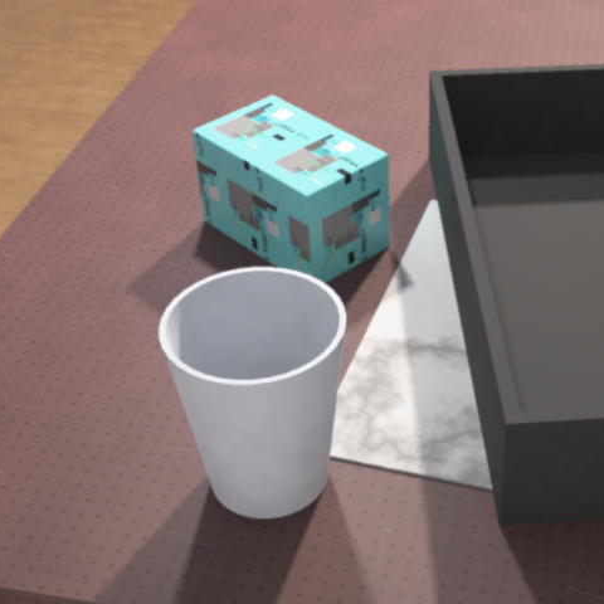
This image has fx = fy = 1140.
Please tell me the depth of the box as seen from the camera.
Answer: Approx. 0.725 m
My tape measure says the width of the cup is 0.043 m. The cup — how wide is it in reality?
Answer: 0.043 m
